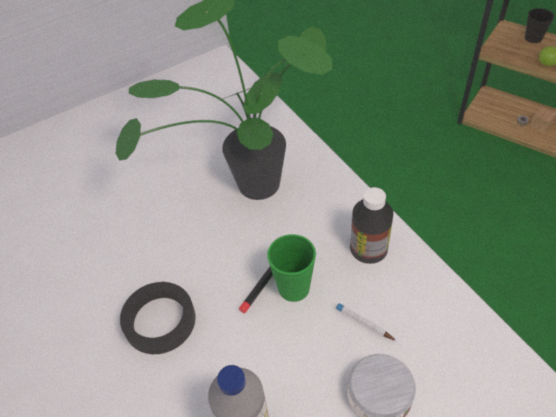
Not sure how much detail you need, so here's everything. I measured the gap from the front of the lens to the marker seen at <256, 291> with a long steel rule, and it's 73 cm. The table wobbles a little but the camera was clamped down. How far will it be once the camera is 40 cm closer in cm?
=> 33 cm
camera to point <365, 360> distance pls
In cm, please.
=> 64.4 cm
